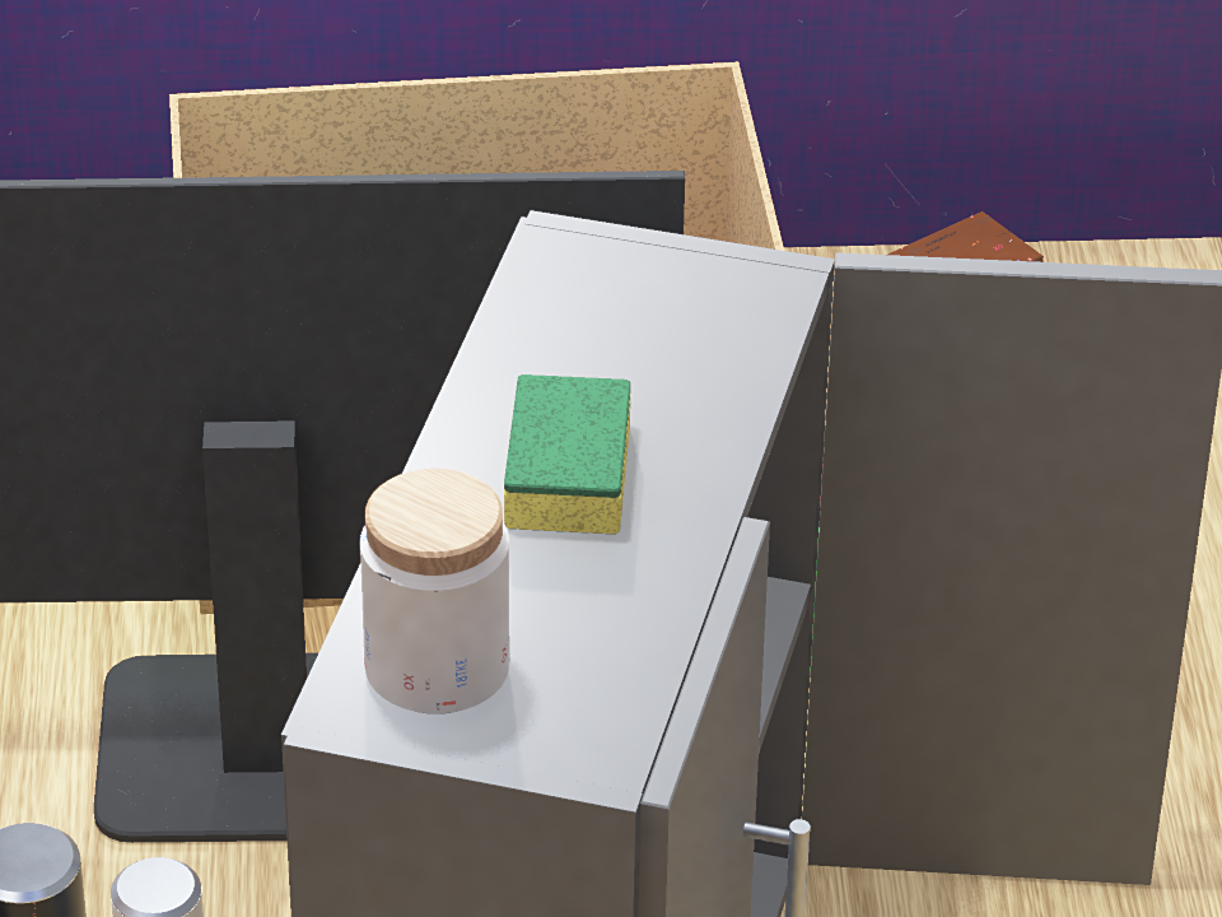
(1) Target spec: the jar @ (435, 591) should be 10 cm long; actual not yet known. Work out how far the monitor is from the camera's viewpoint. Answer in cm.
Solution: 248 cm
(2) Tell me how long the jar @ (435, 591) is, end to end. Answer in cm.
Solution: 12 cm
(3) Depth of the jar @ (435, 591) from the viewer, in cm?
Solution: 194 cm
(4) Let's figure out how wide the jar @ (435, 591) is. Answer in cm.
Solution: 7 cm
